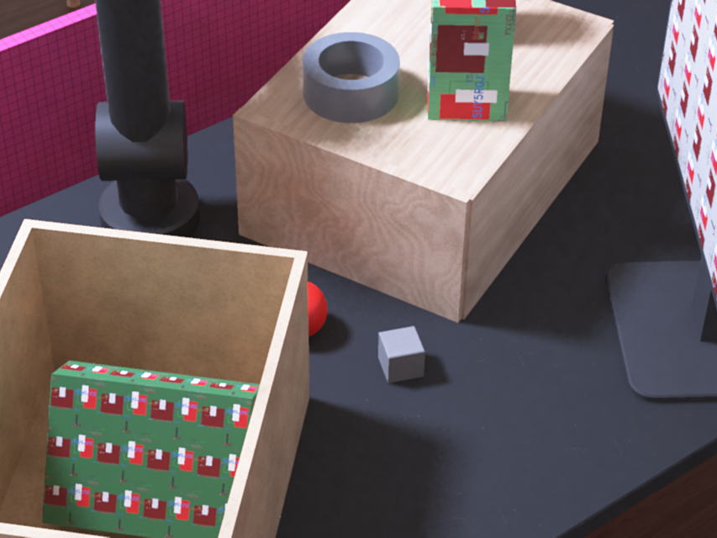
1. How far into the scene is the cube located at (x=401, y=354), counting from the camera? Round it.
1.9 m
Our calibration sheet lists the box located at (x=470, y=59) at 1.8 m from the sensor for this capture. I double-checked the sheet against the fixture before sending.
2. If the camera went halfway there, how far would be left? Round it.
0.9 m
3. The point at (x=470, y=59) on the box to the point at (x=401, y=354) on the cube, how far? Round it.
0.3 m
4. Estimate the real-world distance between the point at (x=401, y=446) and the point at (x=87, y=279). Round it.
0.4 m
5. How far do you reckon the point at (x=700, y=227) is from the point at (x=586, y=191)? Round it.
0.3 m
